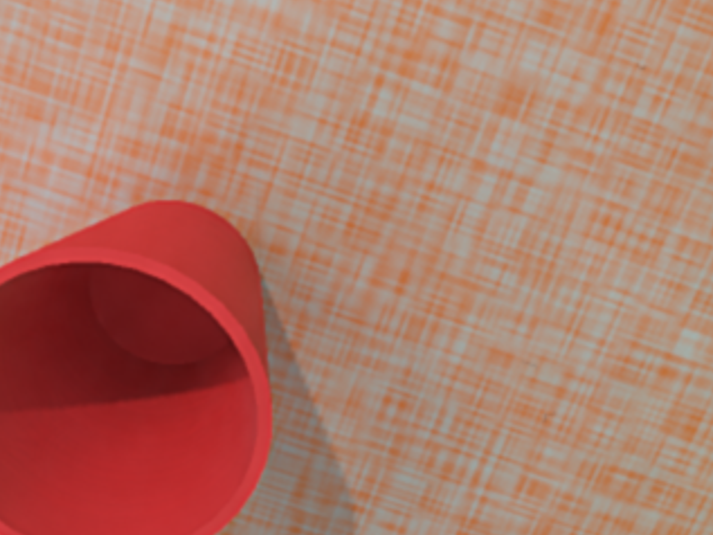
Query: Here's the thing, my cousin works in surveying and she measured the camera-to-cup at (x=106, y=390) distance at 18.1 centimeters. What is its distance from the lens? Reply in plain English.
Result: The stated value is 18.1 centimeters.
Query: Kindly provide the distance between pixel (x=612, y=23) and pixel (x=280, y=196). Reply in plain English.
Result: It comes to 7.3 centimeters.
